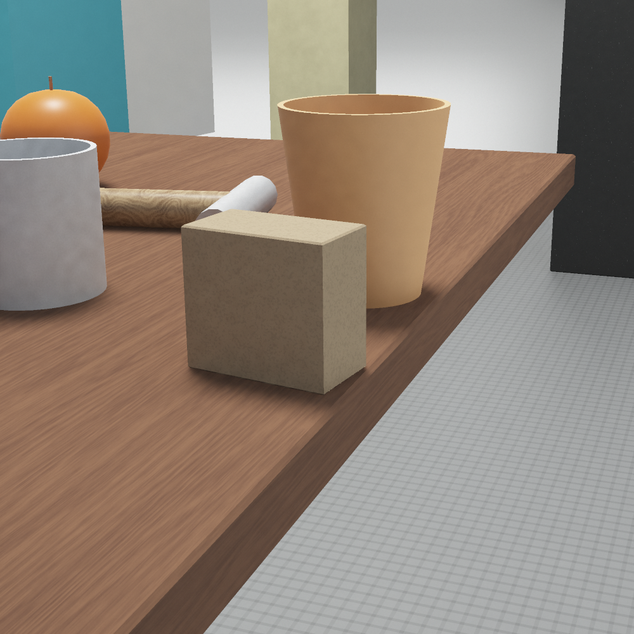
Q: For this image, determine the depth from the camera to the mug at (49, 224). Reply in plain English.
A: 53.6 centimetres.
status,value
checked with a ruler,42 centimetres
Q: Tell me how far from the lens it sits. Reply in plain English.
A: 42 centimetres from the camera.
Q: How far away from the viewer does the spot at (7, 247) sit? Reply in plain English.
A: The camera is 41.9 centimetres from the spot at (7, 247).
